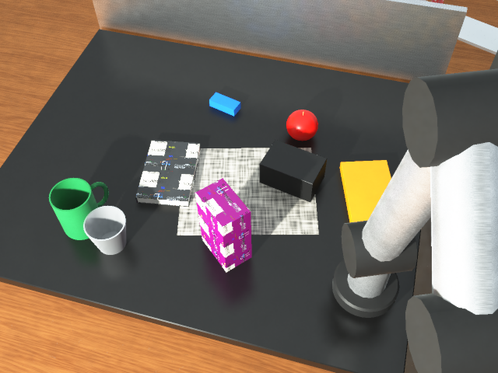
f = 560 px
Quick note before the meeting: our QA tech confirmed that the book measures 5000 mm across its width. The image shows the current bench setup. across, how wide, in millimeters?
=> I think there's been a mix-up: it looks like 124 mm, not 5000 mm.
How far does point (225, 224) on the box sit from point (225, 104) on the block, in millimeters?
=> 493 mm.
